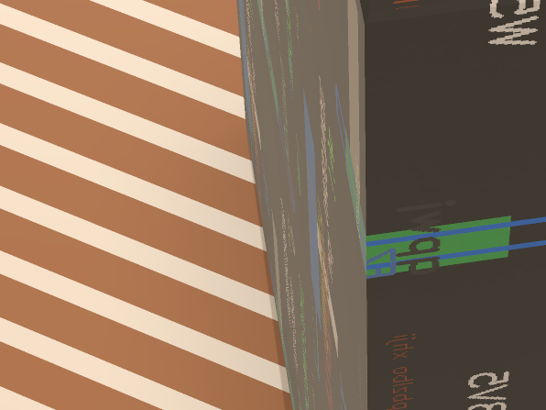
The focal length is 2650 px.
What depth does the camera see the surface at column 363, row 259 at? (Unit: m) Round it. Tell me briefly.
0.32 m from the camera.
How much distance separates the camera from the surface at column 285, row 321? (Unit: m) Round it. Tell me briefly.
Approximately 0.55 m.
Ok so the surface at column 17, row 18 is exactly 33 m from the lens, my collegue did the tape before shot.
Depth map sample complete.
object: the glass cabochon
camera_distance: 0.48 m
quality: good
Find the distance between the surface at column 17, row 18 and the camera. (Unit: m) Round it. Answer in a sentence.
It looks closer to 0.63 m, so I'd double-check that 33 m.
